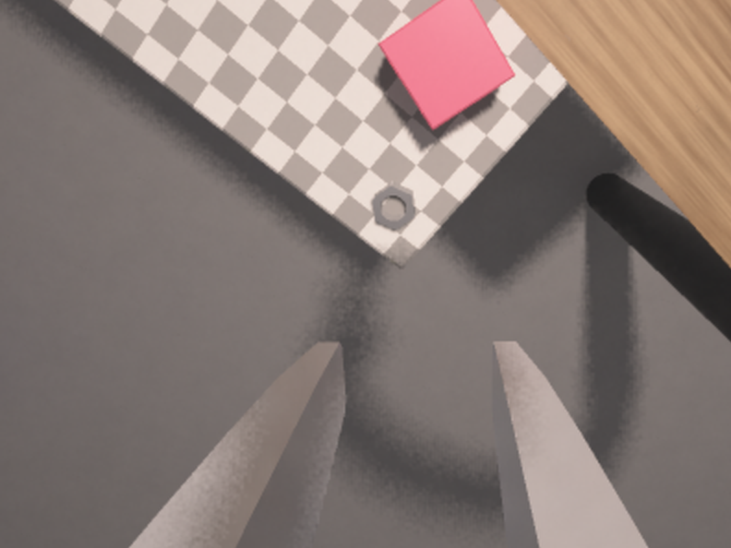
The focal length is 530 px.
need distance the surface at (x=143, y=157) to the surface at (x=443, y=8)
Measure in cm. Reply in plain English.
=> Just about 114.5 cm.
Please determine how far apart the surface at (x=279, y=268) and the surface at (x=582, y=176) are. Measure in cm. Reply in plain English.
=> approx 71.6 cm
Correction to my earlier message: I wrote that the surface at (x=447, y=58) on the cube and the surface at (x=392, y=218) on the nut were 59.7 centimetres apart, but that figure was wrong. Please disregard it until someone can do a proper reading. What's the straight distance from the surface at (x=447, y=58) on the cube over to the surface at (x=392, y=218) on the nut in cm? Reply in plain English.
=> ~8.6 cm
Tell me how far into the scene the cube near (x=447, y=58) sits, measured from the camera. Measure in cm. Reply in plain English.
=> Close to 19.6 cm.
